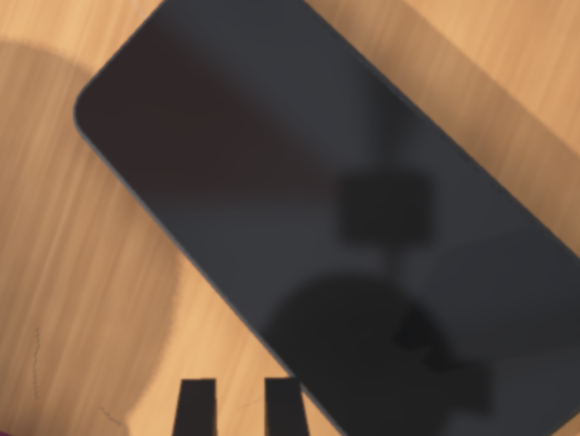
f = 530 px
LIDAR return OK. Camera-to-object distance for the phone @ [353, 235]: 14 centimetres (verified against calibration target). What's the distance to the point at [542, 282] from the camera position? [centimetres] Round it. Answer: 13 centimetres.
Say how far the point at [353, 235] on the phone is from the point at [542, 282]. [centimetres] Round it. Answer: 5 centimetres.
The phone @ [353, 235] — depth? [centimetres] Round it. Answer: 14 centimetres.
